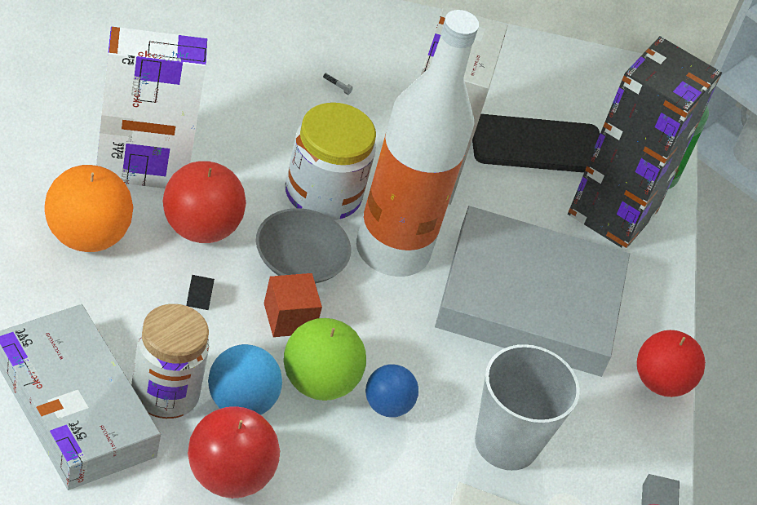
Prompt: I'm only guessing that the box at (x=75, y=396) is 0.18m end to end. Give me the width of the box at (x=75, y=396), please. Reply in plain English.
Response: Around 0.09m, I'd say.

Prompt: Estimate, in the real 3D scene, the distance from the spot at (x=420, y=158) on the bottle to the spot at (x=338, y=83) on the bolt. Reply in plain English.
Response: 0.3m

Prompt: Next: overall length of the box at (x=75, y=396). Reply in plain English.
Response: Approximately 0.16m.

